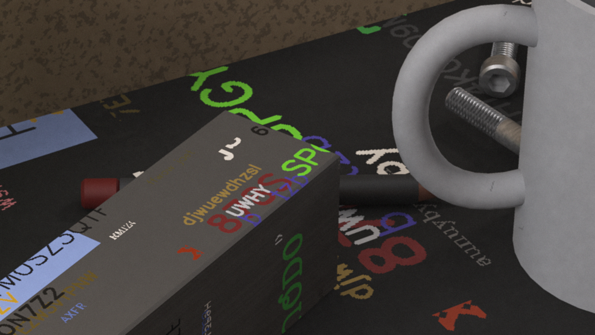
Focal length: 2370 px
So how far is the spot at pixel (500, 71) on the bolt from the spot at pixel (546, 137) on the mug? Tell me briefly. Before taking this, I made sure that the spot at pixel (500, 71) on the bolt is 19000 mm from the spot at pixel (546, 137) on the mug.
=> I think there's been a mix-up: it looks like 99 mm, not 19000 mm.
